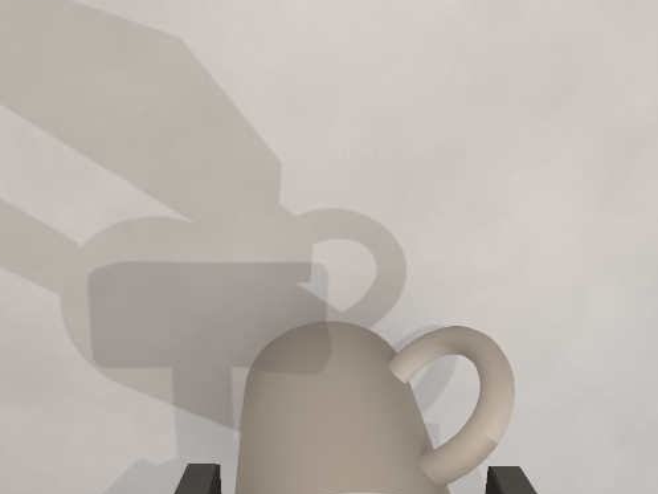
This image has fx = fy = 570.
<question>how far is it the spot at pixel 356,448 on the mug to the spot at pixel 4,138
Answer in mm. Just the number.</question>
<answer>154</answer>
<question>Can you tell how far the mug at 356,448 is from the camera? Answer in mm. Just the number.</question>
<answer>158</answer>
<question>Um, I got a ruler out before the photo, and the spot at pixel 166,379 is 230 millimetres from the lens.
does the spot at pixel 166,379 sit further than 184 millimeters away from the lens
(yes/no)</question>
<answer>yes</answer>
